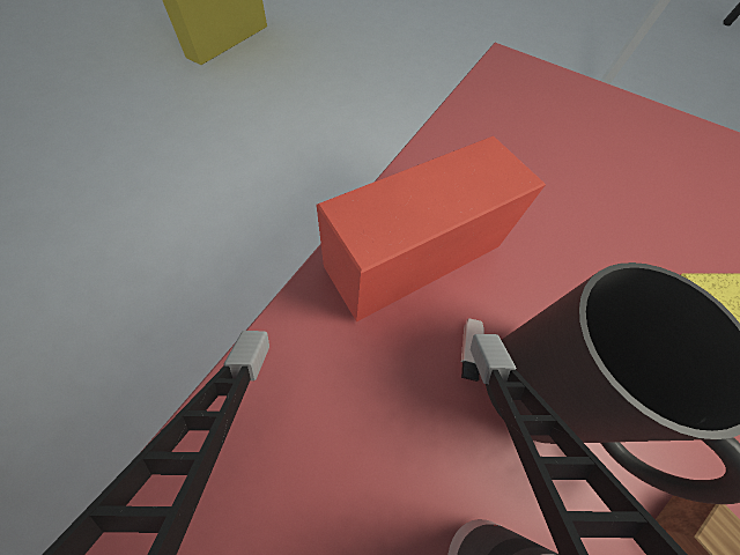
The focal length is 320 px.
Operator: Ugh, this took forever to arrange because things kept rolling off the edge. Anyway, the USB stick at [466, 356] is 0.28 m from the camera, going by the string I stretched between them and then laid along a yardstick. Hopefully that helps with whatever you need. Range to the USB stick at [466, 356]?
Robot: 0.28 m
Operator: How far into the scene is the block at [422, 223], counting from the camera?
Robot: 0.236 m
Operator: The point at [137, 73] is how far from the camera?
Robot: 1.723 m
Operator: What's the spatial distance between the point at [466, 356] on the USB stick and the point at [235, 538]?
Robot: 0.217 m
